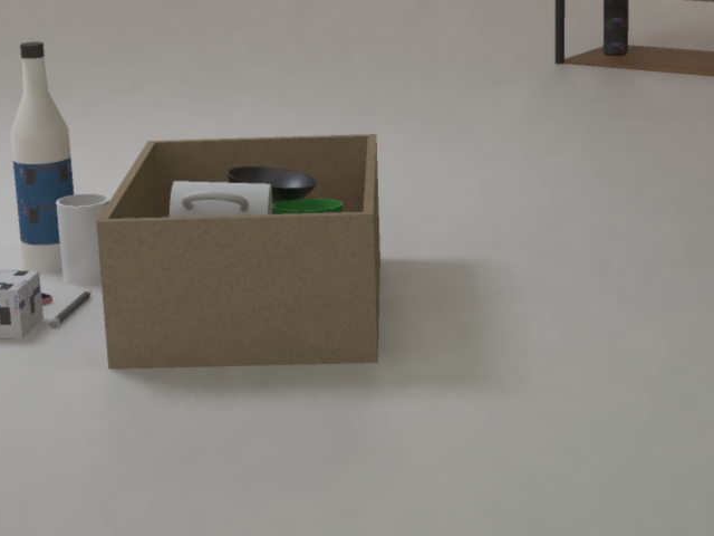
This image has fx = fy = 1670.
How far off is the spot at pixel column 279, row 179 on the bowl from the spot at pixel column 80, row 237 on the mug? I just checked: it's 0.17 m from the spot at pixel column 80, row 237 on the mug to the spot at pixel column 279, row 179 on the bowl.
0.17 m
